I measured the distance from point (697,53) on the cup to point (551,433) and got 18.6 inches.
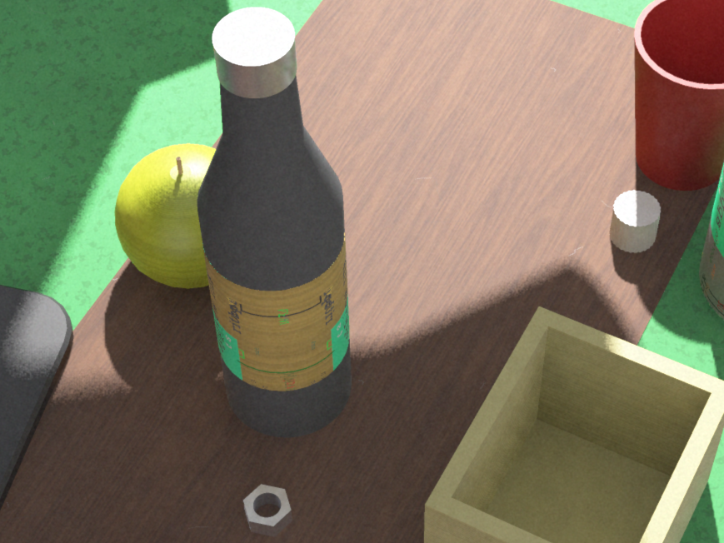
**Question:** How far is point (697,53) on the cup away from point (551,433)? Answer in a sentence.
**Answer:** I'll go with the given 18.6 inches.

